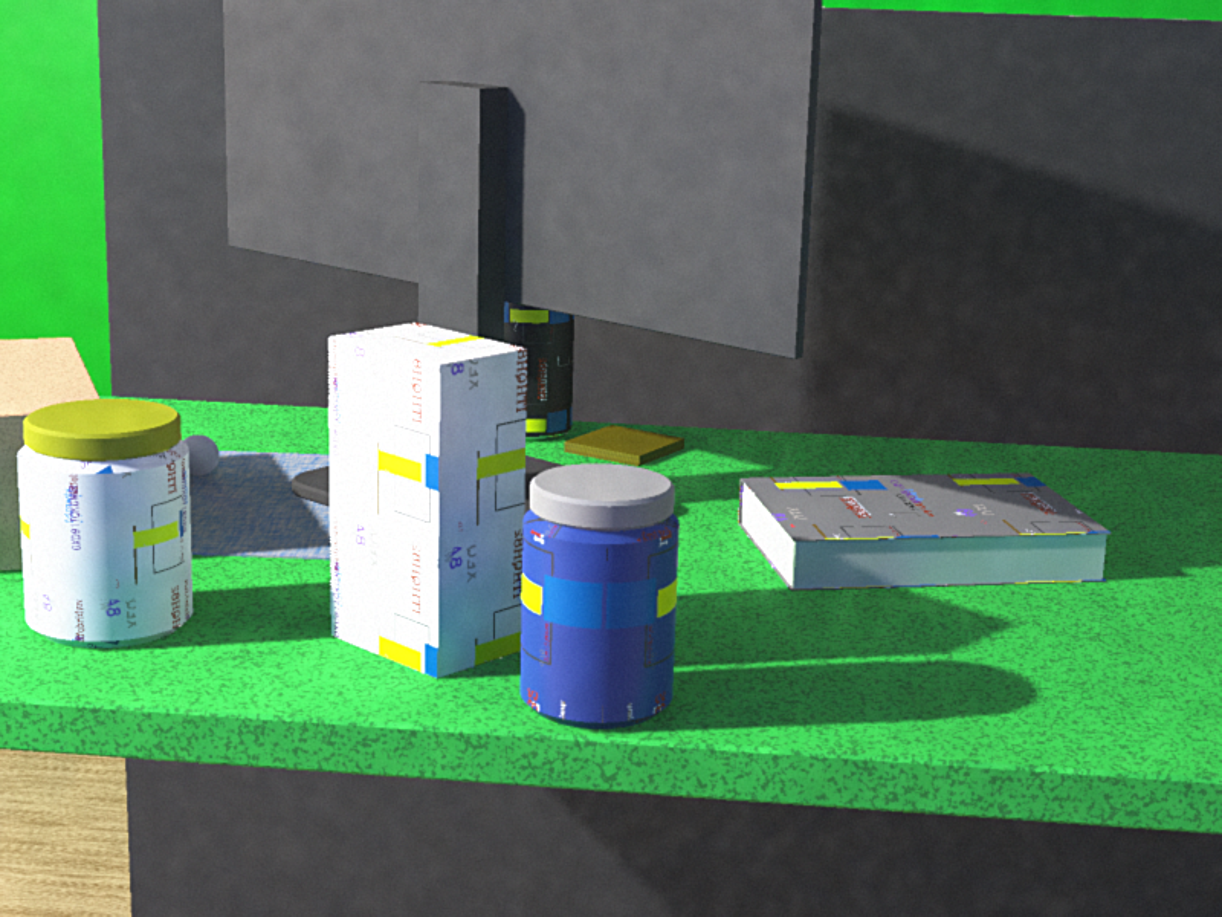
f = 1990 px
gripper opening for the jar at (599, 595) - 7.5 centimeters
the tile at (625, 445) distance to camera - 148.2 centimeters
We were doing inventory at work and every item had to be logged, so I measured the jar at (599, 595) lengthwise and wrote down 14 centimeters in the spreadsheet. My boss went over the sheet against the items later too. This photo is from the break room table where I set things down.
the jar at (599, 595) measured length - 14 centimeters
